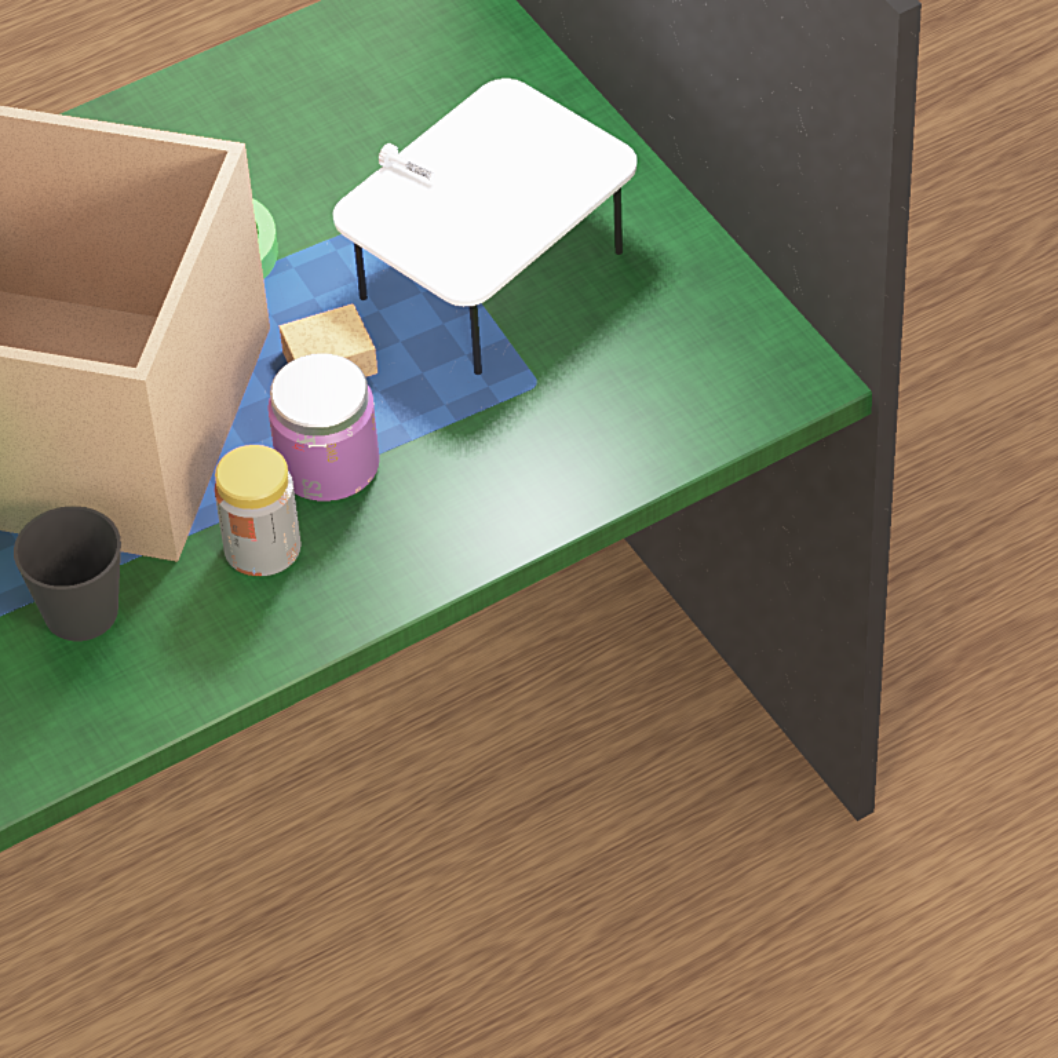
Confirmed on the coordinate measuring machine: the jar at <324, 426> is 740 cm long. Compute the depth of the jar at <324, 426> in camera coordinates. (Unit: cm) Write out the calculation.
740 cm can't be right, so I'll go by the picture.
Physical size ≈ 11.9 cm
Edges: (314, 354), (332, 499)
Apparent size = √((332 - 314)² + (499 - 354)²) = 146 px
Focal length ≈ 3690 px
Distance = focal length · physical size / apparent size = 3690 · 11.9 / 146 = 300.8 cm
